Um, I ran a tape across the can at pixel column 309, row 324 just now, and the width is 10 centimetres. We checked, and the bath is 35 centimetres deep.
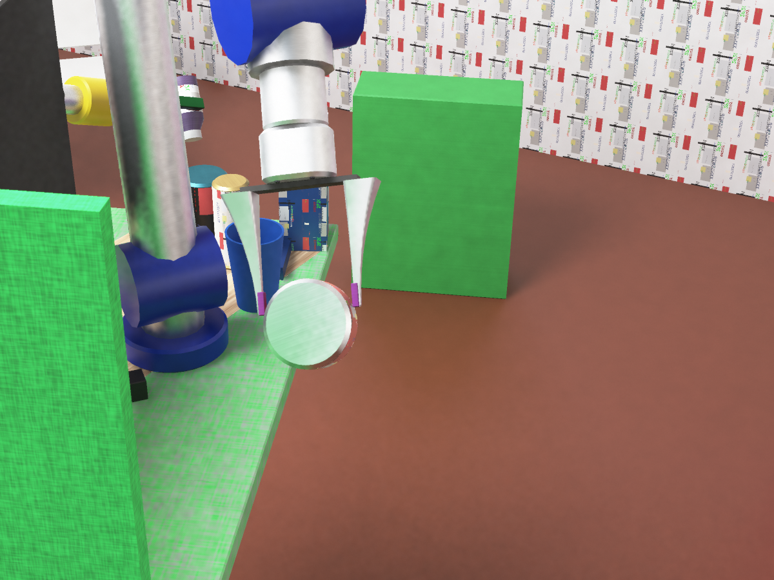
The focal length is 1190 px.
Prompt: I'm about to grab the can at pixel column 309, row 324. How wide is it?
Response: 10 centimetres

